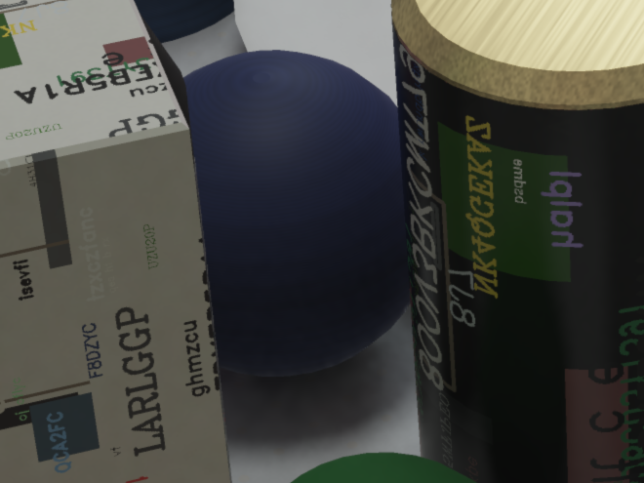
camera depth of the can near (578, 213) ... 53 cm
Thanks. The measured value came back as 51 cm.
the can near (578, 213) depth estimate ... 51 cm
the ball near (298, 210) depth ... 58.5 cm
